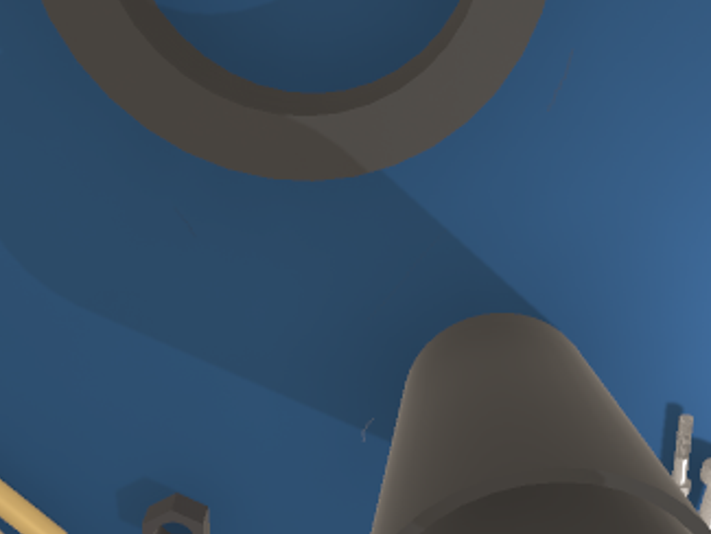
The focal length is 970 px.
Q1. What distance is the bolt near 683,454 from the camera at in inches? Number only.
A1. 10.2

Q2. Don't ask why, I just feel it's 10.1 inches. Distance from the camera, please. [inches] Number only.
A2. 10.2

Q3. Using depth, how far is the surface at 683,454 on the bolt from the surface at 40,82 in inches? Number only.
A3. 7.4

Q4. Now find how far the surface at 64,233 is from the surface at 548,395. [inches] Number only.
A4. 4.9

